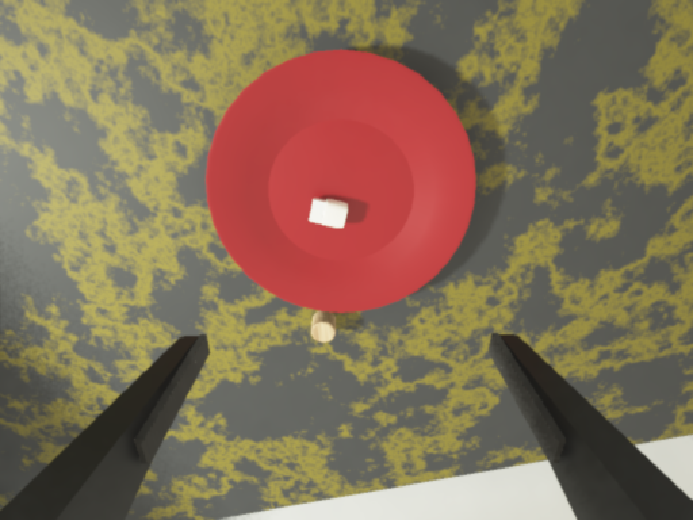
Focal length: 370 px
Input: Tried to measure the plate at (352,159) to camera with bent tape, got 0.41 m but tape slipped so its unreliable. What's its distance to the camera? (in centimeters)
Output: Roughly 31 cm.
